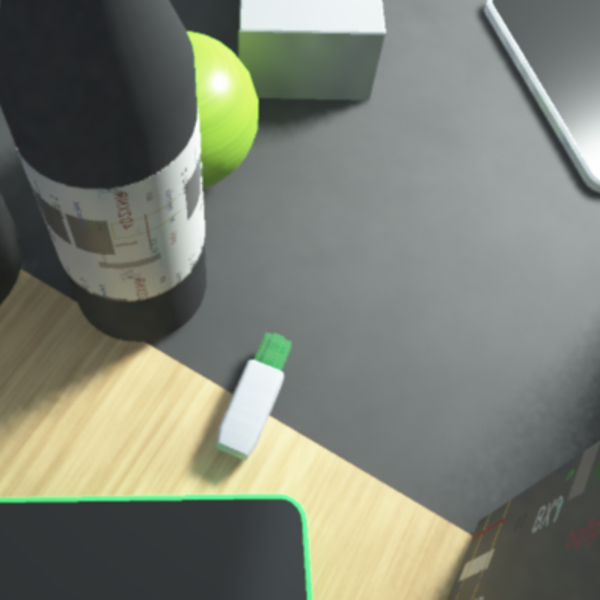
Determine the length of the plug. approx. 5.2 cm
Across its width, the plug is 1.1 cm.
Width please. 1.1 cm
